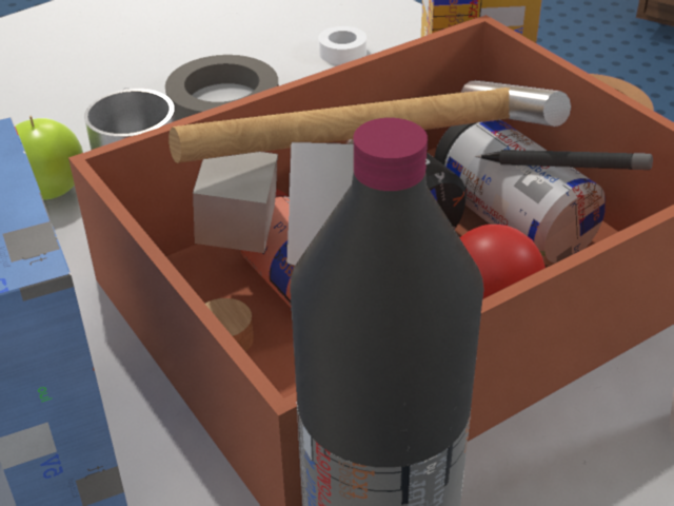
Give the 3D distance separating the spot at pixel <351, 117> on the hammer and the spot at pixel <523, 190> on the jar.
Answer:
153 mm
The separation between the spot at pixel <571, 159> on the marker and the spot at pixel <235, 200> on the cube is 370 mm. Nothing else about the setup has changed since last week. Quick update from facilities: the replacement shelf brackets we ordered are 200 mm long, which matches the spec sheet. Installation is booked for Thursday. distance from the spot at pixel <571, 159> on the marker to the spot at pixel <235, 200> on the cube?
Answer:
370 mm
